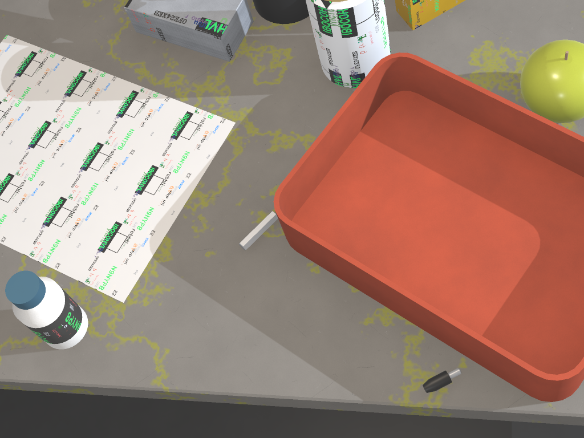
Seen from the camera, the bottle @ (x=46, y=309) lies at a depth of 31.7 inches.
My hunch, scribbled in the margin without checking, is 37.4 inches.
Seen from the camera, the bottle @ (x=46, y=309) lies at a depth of 31.7 inches.
